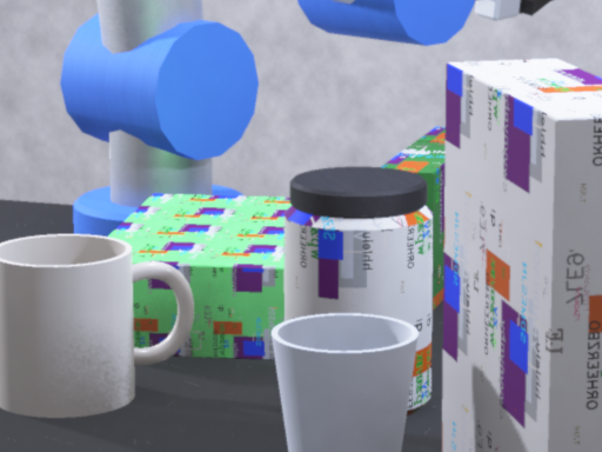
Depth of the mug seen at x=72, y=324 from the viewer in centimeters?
120.6 centimeters
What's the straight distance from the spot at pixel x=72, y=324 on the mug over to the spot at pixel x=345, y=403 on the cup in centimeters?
21.5 centimeters
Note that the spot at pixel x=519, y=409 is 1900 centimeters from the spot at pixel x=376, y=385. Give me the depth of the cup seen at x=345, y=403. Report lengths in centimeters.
105.5 centimeters
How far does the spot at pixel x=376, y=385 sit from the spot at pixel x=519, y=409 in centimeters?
That 1900 centimeters doesn't fit this picture. I'd estimate 8.1 centimeters.
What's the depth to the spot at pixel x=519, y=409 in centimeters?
100.8 centimeters
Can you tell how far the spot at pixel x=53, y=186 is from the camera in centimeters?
447.1 centimeters
